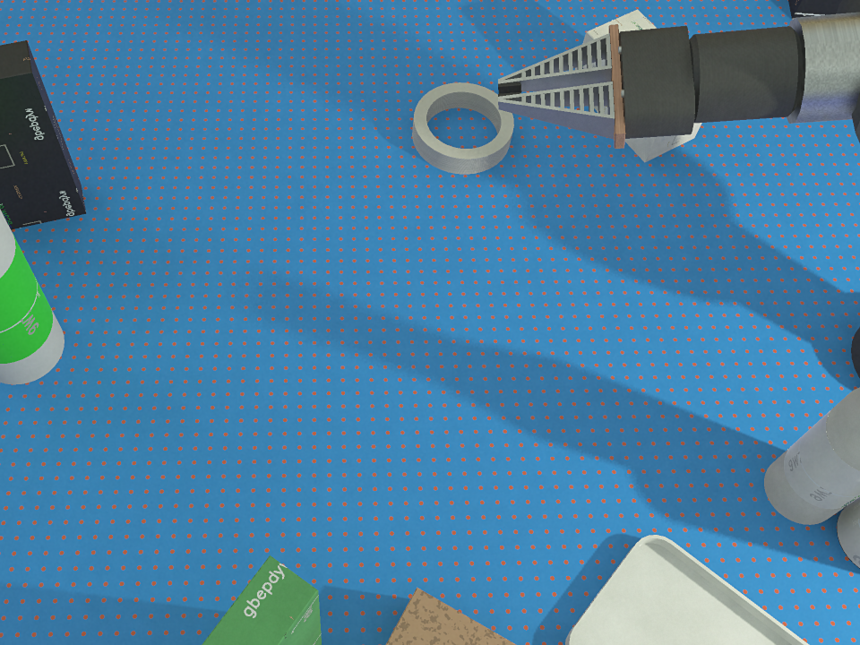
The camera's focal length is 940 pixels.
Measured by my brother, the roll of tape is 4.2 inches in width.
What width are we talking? 4.2 inches
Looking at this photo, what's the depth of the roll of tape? 39.2 inches
